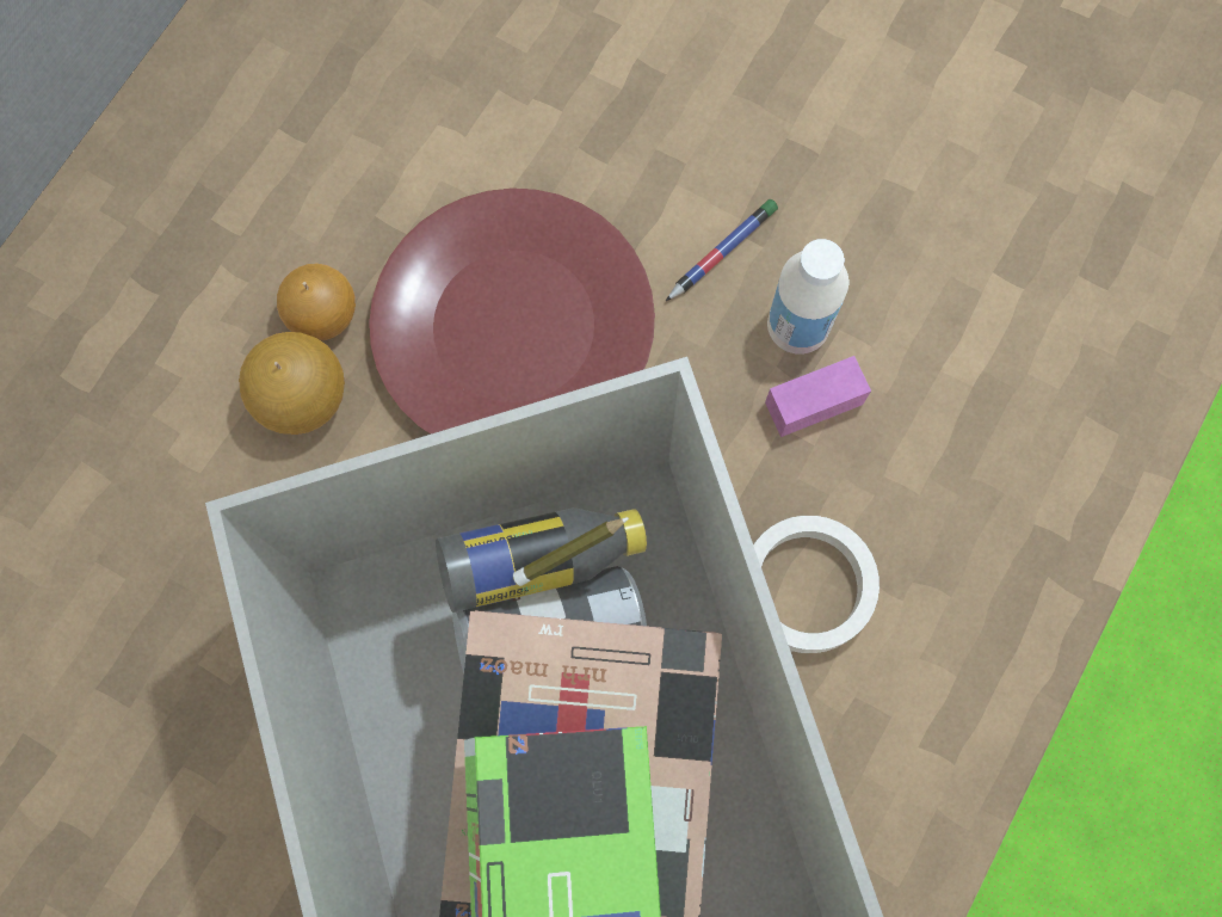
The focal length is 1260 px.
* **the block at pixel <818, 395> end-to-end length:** 7.6 centimeters.
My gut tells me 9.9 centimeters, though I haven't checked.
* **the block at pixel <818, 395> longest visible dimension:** 7.6 centimeters.
